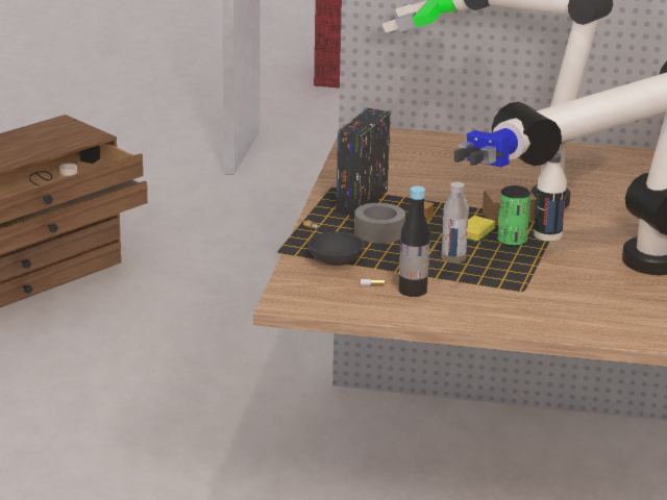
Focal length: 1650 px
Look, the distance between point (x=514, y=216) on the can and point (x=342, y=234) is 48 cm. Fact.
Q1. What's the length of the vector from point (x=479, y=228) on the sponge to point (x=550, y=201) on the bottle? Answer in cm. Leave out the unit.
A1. 21

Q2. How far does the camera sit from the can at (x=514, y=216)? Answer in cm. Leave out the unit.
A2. 459

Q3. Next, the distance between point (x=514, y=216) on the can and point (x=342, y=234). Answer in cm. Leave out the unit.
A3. 48

